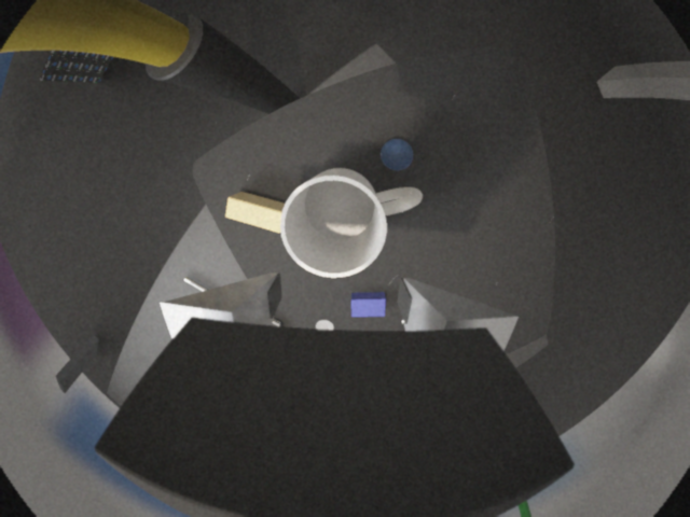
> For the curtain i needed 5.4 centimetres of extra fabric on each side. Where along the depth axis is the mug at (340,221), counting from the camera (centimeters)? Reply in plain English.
Close to 25.8 centimetres.
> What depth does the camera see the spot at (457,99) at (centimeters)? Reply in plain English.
Estimated at 20.1 centimetres.
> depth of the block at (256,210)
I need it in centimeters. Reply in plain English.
About 22.7 centimetres.
